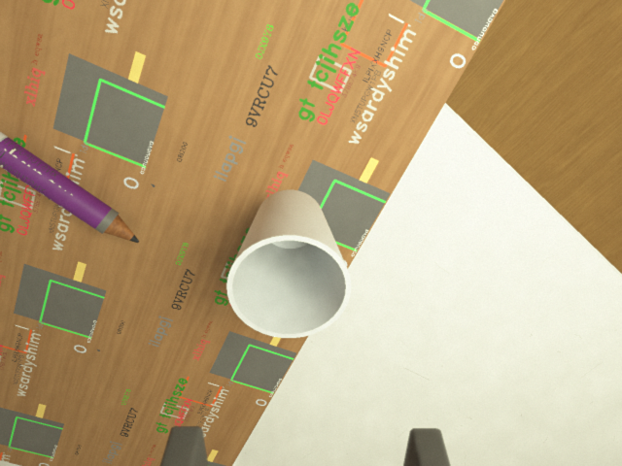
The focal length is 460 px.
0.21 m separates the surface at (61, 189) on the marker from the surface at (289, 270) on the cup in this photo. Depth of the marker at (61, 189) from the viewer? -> 0.397 m
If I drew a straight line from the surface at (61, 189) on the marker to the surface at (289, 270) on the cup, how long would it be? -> 0.21 m
